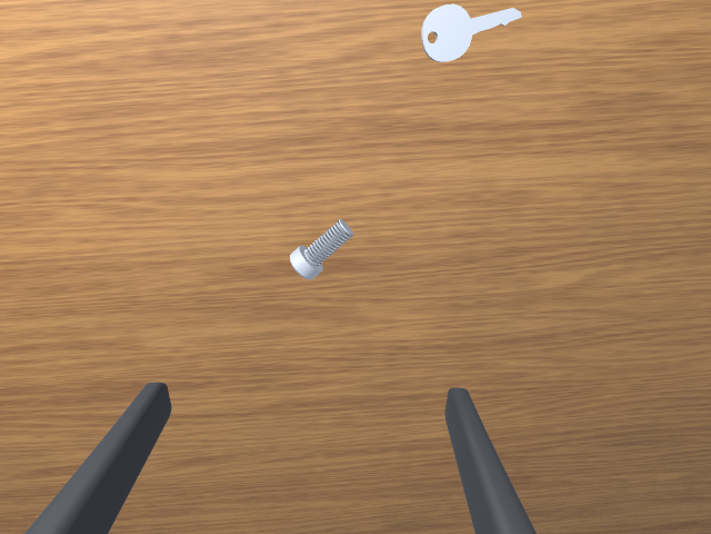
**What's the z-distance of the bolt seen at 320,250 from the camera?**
Roughly 18.3 centimeters

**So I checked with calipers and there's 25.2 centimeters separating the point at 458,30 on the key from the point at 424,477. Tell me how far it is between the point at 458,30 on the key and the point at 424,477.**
25.2 centimeters

